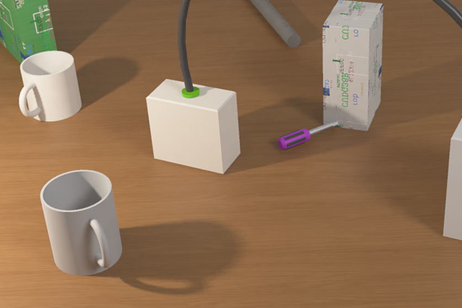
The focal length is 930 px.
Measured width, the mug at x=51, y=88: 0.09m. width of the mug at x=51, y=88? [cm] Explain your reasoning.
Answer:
Real size ≈ 9.0 cm (your figure)
Answer: 9.0 cm
